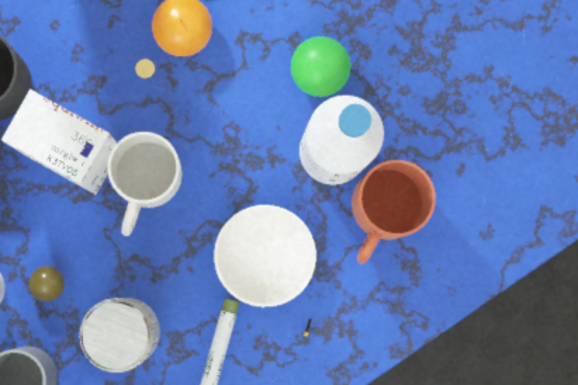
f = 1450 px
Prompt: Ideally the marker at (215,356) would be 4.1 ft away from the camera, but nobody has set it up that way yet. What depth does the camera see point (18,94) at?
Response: around 5.2 ft

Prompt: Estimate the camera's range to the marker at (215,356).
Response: around 5.3 ft

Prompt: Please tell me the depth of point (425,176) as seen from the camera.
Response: around 5.1 ft

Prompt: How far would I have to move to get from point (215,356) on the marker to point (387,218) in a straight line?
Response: around 0.8 ft

